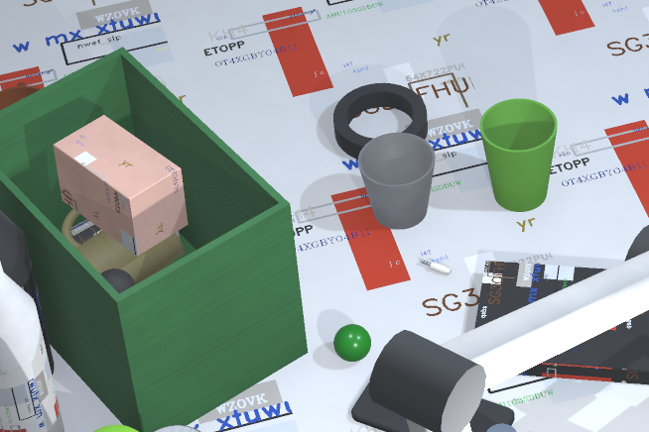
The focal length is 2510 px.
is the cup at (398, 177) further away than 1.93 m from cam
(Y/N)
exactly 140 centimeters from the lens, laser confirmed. N
